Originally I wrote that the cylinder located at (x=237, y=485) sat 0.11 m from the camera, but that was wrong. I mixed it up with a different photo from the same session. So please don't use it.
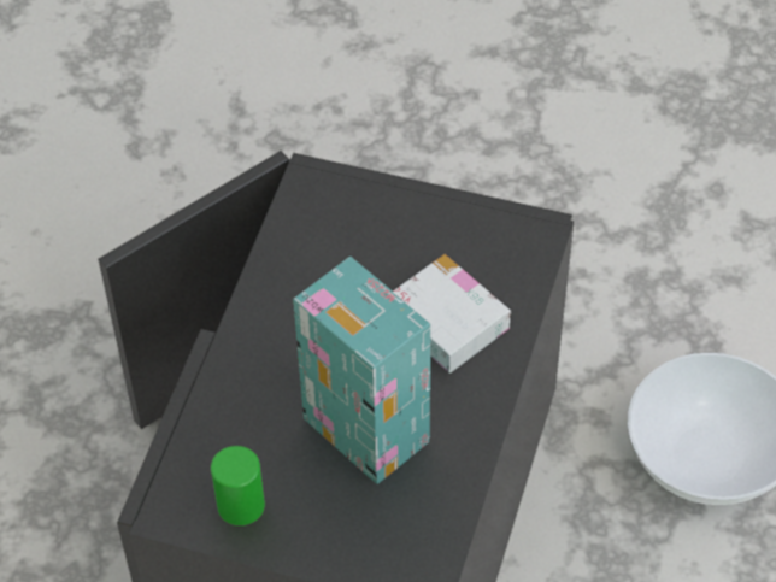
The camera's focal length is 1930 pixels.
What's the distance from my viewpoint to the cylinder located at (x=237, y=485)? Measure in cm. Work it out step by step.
True size ≈ 3.7 cm
Edges: (215, 489), (260, 481)
Apparent size = √((260 - 215)² + (489 - 481)²) = 46 px
Distance = focal length · true size / apparent size = 1930 · 3.7 / 46 = 155.2 cm
